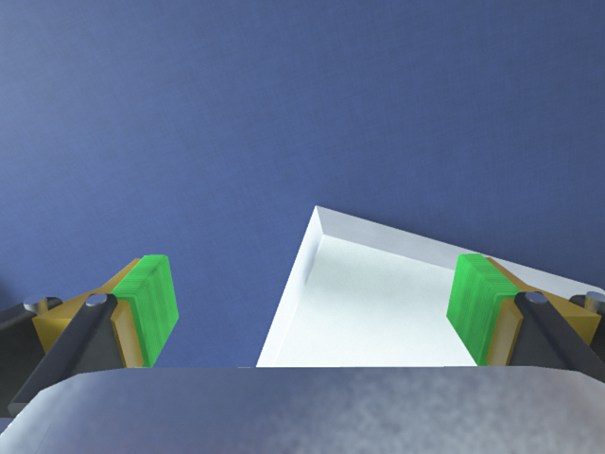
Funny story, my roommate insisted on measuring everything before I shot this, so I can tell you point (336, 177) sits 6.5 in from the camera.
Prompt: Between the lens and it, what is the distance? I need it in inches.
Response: 6.5

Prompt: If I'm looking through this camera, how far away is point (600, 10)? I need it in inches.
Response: 5.5

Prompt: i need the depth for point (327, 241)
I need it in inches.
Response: 5.5

